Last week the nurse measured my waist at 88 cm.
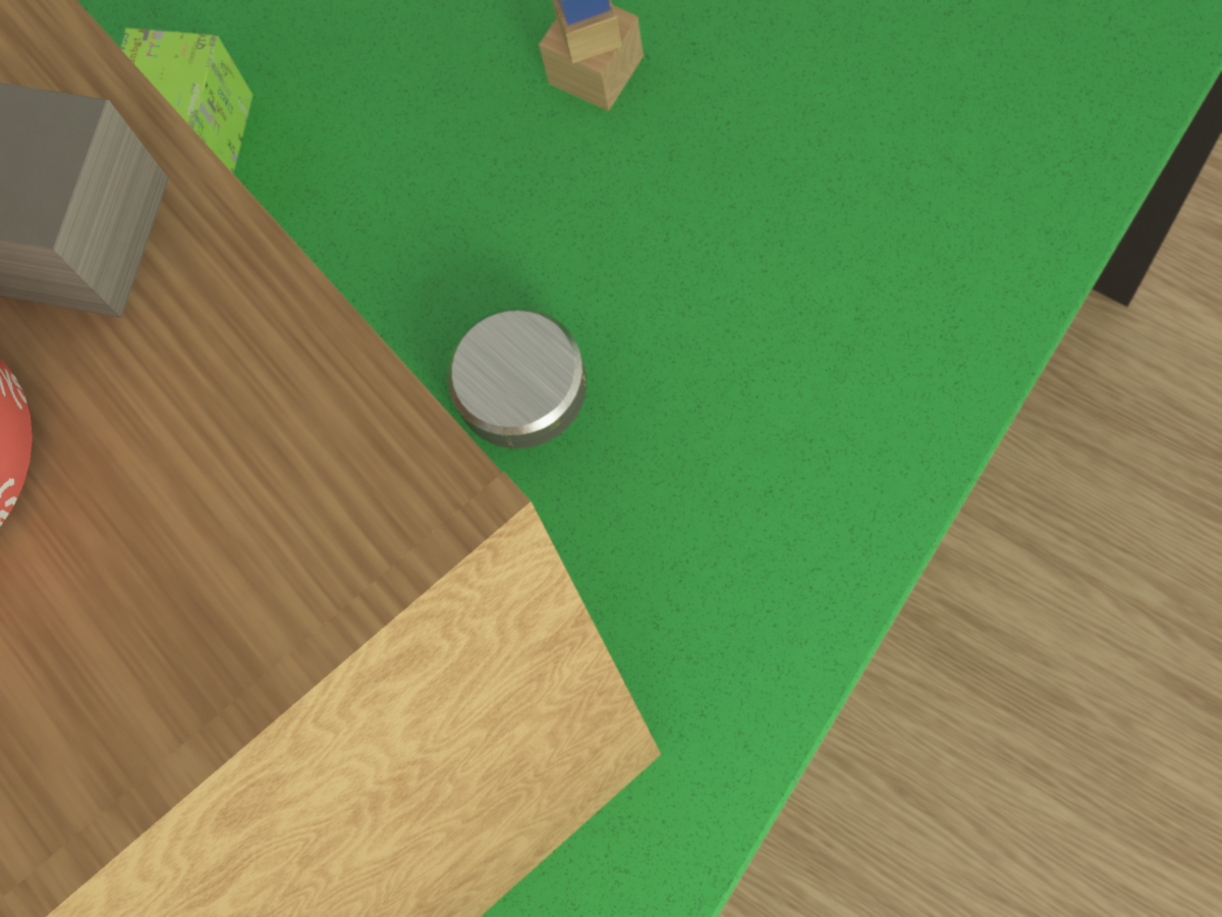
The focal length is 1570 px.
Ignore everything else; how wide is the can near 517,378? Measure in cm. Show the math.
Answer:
Distance ~ 97.2 cm
Edge pixels: (453, 399), (580, 357)
Size in pixels = sqrt((580 - 453)**2 + (399 - 357)**2) = 134 px
Real size = distance * size in pixels / focal length = 97.2 * 134 / 1570 = 8.3 cm
